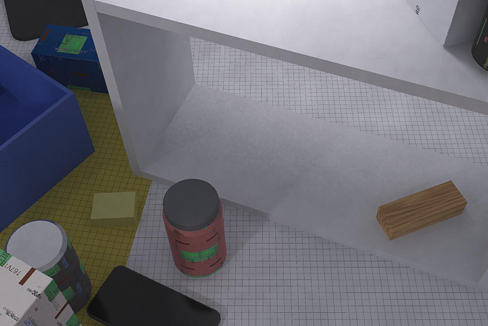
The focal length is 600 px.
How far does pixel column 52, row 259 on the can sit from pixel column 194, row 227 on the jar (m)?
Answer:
About 0.15 m apart.
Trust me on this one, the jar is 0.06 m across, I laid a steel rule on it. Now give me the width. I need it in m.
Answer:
The stated value is 0.06 m.
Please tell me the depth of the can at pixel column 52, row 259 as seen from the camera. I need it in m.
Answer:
That's 0.59 m.
